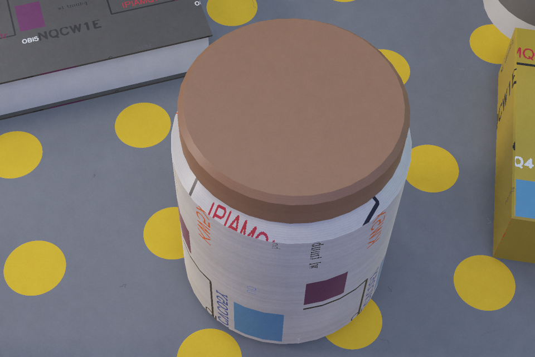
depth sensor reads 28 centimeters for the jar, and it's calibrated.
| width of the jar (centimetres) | 8 |
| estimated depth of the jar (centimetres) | 28 |
